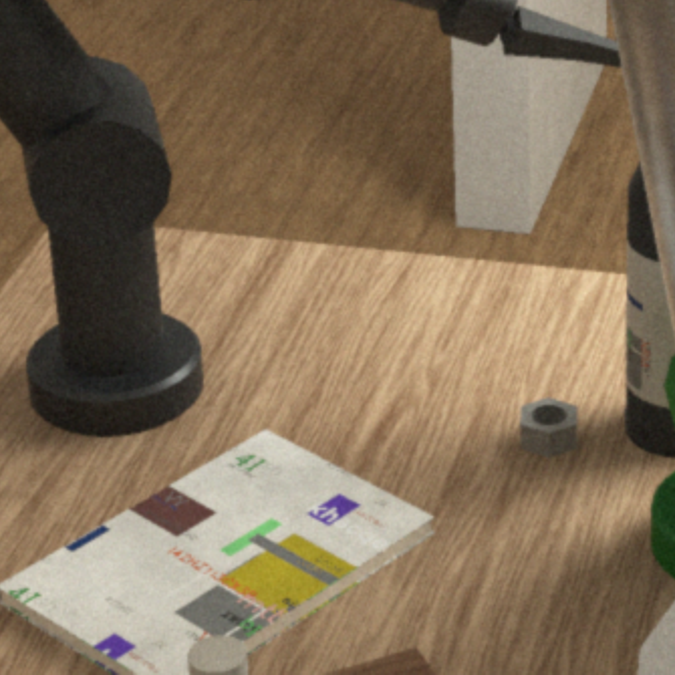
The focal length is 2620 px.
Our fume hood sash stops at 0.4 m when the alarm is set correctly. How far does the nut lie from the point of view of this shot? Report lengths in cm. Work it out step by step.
True size ≈ 3.8 cm
Endpoints: (520, 427), (577, 427)
Size in pixels = 577 - 520 = 57 px
Distance = focal length · true size / size in pixels = 2620 · 3.8 / 57 = 174.7 cm
